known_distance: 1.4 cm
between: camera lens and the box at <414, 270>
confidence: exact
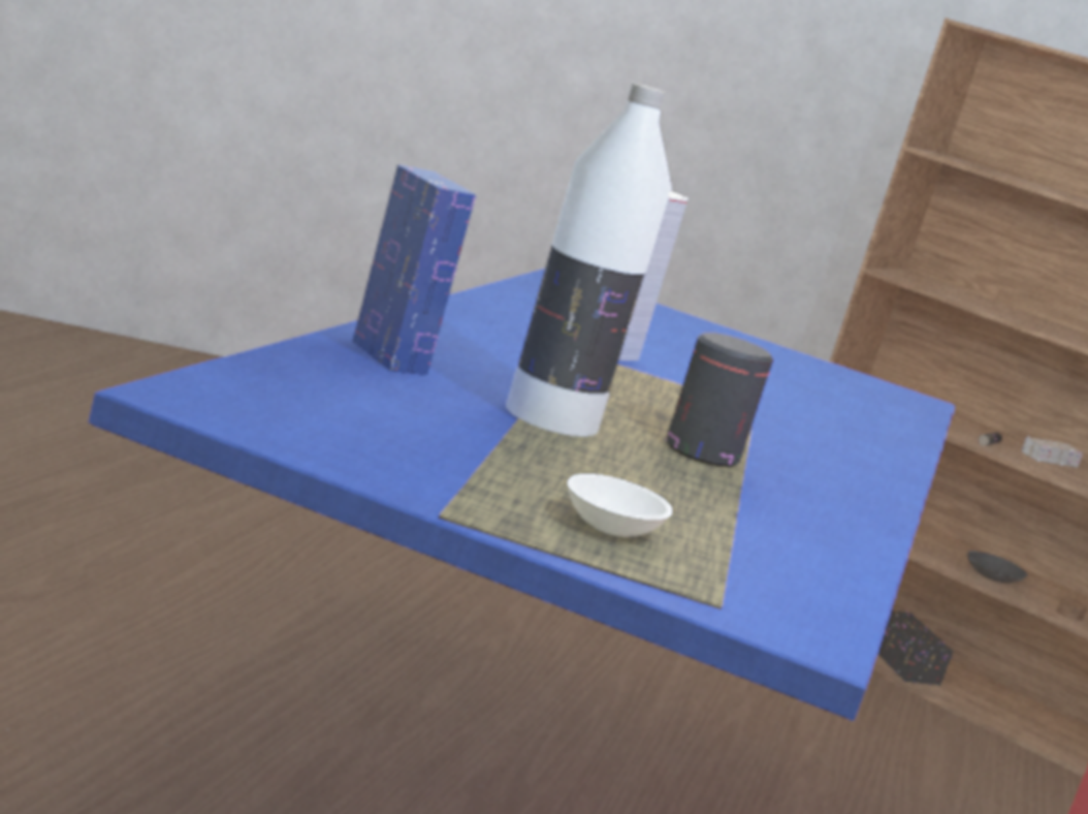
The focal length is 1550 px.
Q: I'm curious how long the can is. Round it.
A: 0.1 m
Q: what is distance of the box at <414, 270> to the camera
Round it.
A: I think there's been a mix-up: it looks like 1.4 m, not 1.4 cm.
